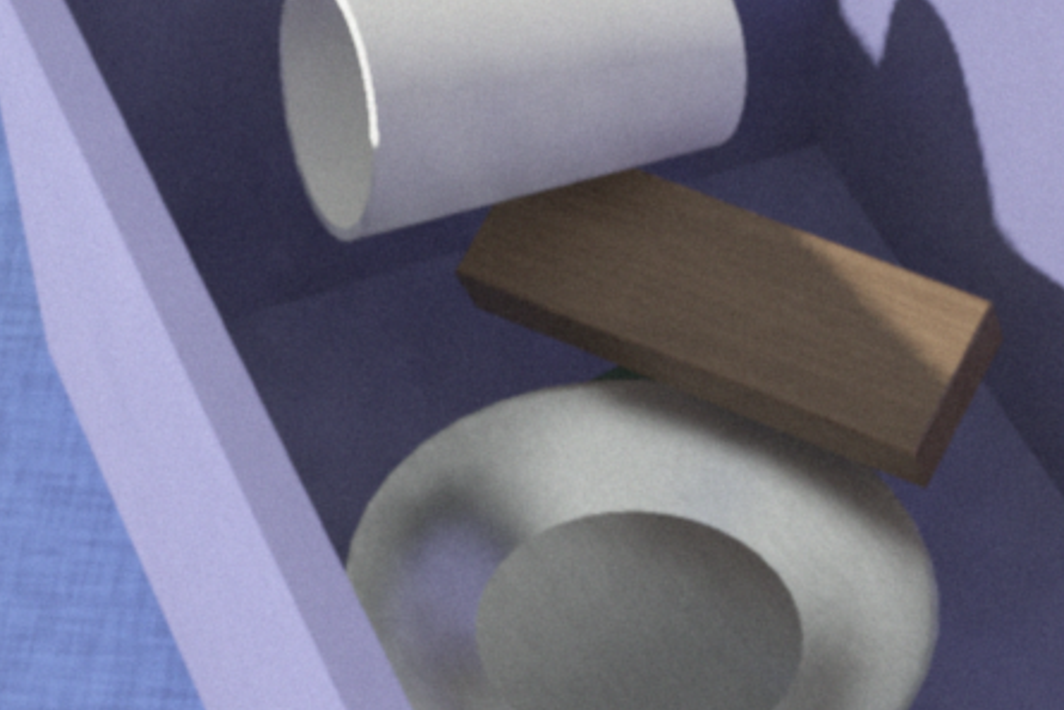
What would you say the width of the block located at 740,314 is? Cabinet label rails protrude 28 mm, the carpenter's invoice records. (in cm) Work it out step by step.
Depth ≈ 83.2 cm
Endpoints: (693, 392), (764, 217)
Size in the image = √((764 - 693)² + (392 - 217)²) = 189 px
Focal length ≈ 3120 px
Actual size = depth · size in the image / focal length = 83.2 · 189 / 3120 = 5.0 cm
